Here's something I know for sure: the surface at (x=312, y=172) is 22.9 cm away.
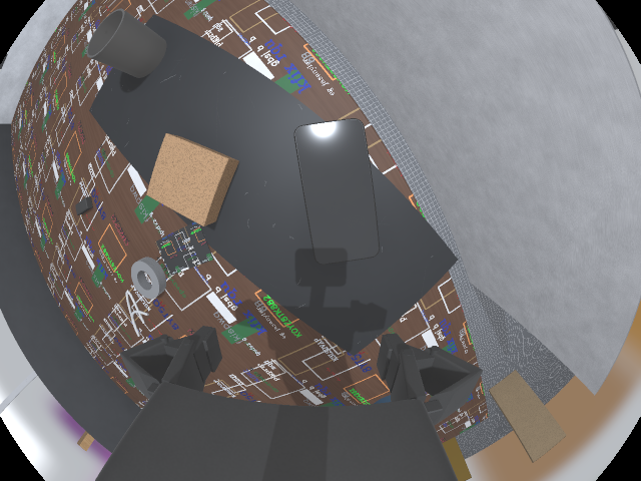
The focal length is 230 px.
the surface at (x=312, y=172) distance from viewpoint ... 22.9 cm
